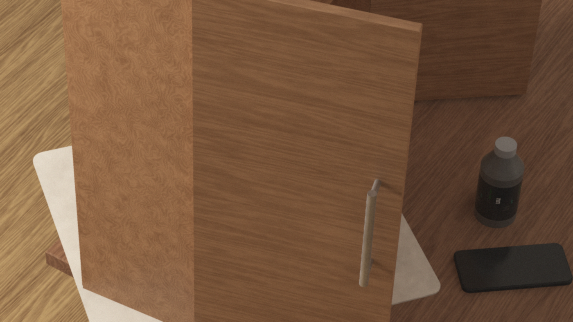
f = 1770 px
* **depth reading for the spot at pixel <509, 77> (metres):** 2.65
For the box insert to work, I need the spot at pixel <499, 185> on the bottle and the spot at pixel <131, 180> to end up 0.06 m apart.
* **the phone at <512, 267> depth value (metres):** 2.42
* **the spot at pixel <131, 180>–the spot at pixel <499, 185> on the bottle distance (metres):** 0.54
